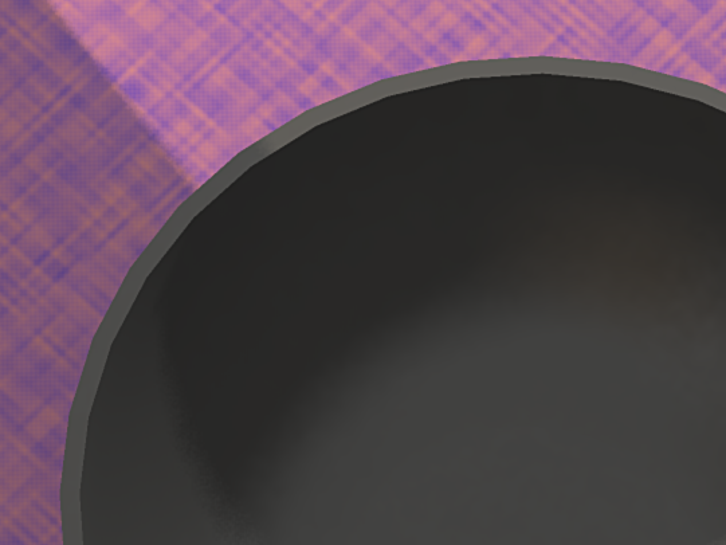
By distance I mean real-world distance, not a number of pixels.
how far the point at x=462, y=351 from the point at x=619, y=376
Roughly 26 millimeters.
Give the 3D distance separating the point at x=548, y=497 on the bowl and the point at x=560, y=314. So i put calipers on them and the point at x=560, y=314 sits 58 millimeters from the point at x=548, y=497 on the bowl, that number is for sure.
You said it's 58 millimeters.
